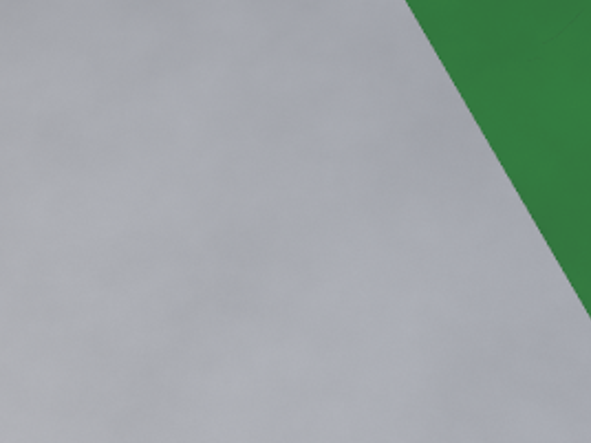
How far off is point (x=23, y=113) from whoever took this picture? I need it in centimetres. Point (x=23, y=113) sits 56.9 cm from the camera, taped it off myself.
56.9 cm
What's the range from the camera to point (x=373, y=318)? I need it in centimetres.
50.5 cm
